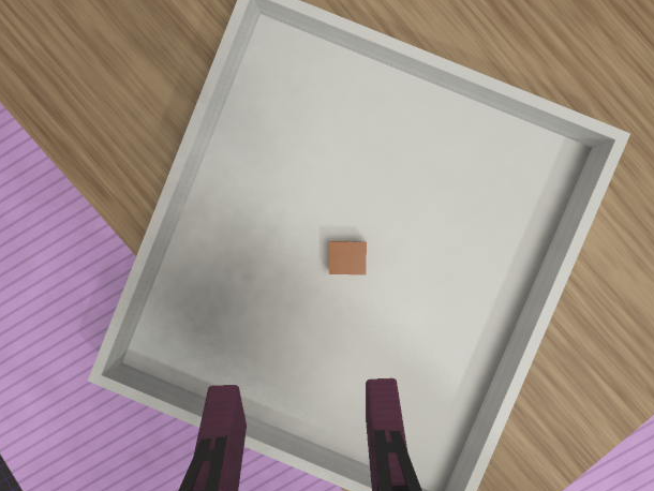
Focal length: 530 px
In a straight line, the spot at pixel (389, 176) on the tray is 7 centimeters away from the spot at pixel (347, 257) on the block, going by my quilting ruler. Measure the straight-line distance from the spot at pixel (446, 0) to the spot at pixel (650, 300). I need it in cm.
27.2 centimeters
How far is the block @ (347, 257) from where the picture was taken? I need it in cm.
38.3 centimeters
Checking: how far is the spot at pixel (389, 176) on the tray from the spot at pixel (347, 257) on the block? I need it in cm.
7 centimeters
